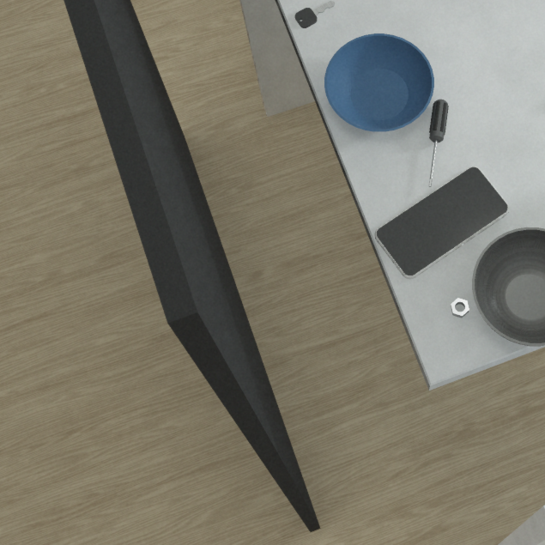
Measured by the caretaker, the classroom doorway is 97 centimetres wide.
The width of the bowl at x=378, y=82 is 13 centimetres.
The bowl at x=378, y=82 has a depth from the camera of 142 centimetres.
